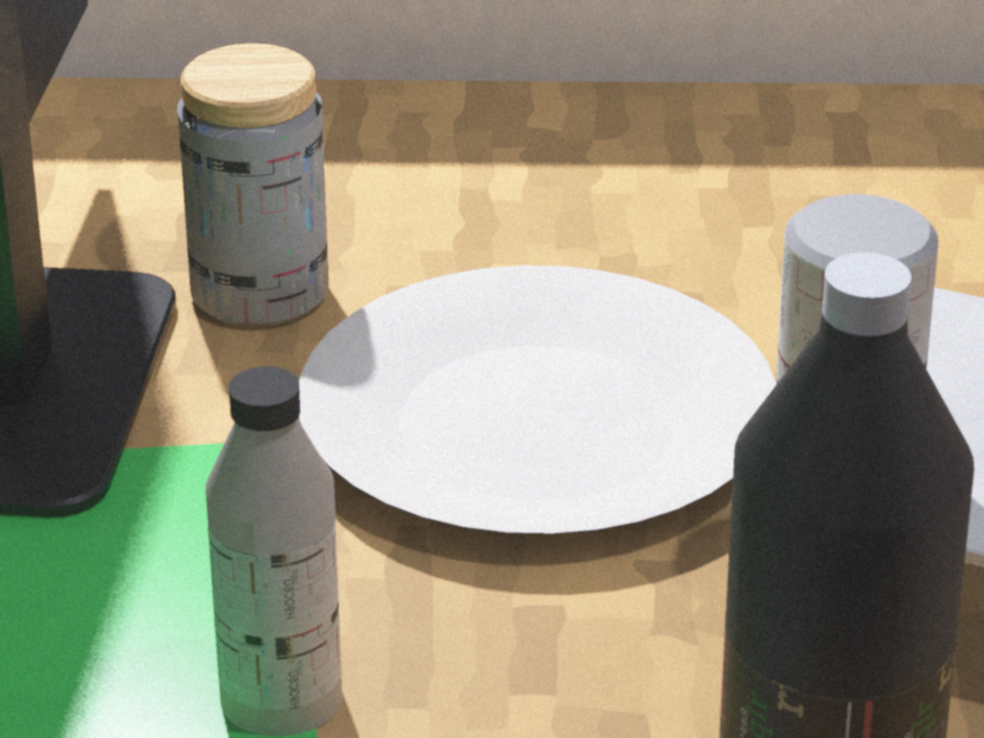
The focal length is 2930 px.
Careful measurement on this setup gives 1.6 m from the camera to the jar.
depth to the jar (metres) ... 1.6
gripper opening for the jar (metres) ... 0.08
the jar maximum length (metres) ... 0.16
